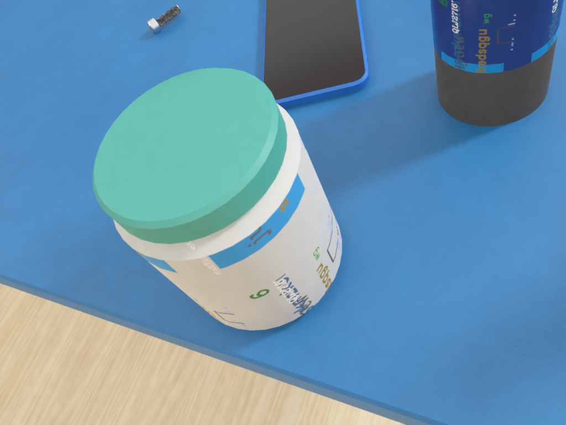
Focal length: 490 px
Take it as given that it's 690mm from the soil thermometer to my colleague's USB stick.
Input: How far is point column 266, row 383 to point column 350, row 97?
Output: 955mm.
